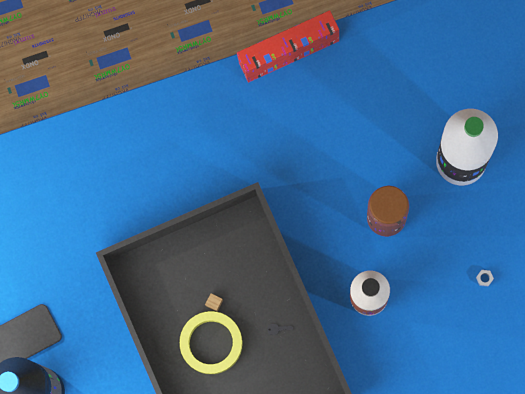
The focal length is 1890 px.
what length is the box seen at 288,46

18 cm

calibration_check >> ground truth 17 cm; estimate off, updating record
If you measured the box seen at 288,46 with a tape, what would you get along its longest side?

17 cm

